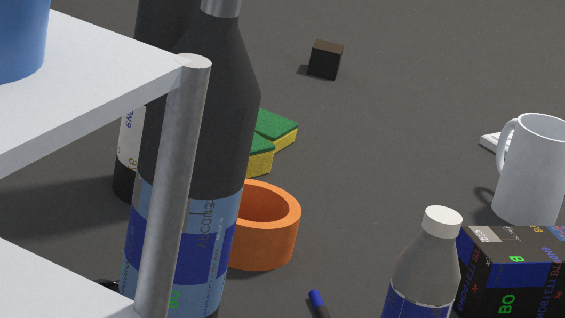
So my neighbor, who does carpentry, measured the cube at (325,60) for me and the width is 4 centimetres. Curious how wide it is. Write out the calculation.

Actual size ≈ 4.0 cm (as stated)
Answer: 4.0 cm
